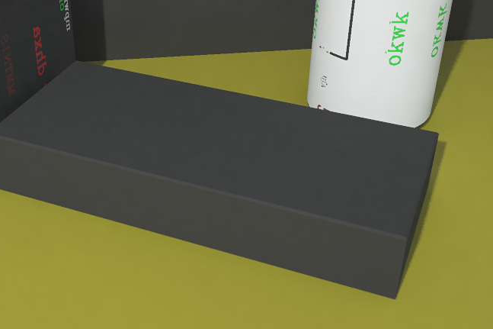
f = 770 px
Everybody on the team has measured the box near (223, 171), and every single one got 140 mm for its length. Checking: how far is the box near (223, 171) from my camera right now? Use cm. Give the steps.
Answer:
Actual size = 14.0 cm, as given
Endpoints: (20, 105), (418, 216)
Size in pixels = √((418 − 20)² + (216 − 105)²) = 413 px
Distance from the camera = focal length × actual size ÷ size in pixels = 770 × 14.0 ÷ 413 = 26.1 cm
